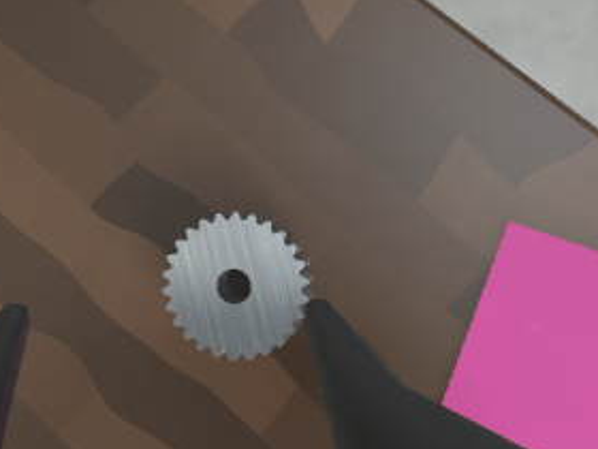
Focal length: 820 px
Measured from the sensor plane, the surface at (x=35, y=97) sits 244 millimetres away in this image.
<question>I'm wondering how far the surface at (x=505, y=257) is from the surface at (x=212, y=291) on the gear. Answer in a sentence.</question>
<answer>The surface at (x=212, y=291) on the gear and the surface at (x=505, y=257) are 79 millimetres apart.</answer>
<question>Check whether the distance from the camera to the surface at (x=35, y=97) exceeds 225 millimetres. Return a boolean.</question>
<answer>True</answer>
